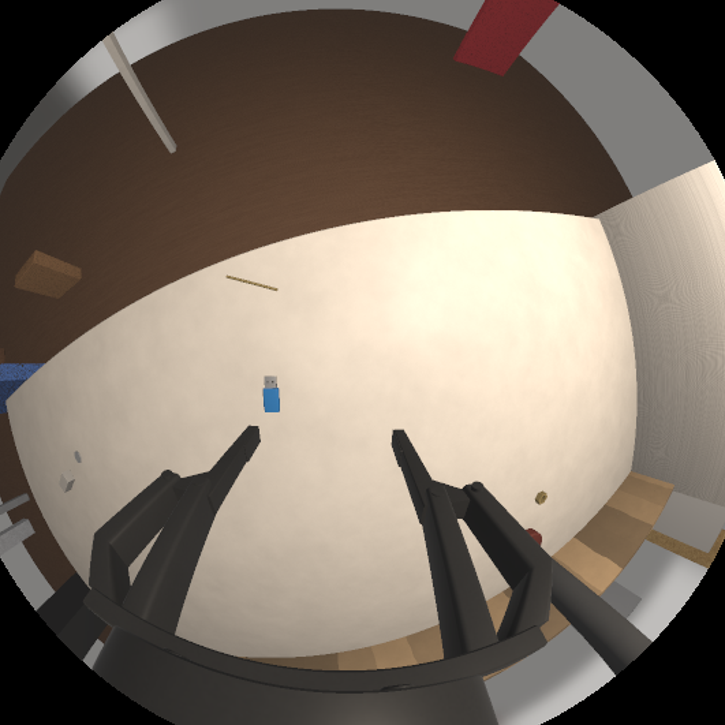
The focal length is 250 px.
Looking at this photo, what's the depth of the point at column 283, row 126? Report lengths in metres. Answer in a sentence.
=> The point at column 283, row 126 has a depth from the camera of 0.845 meters.
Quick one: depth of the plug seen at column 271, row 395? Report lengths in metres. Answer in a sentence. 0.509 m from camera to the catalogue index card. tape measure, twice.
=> In camera coordinates, the plug seen at column 271, row 395 has a depth of 0.238 meters.
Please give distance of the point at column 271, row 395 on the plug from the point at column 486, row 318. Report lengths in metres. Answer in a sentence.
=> The 3D distance between the point at column 271, row 395 on the plug and the point at column 486, row 318 comes to 0.26 meters.
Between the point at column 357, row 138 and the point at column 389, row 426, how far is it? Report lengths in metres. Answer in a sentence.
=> Measured in 3D, the distance from the point at column 389, row 426 to the point at column 357, row 138 is 1.326 meters.
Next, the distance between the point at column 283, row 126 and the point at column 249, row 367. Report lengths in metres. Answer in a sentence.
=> The 3D distance between the point at column 283, row 126 and the point at column 249, row 367 comes to 1.37 meters.
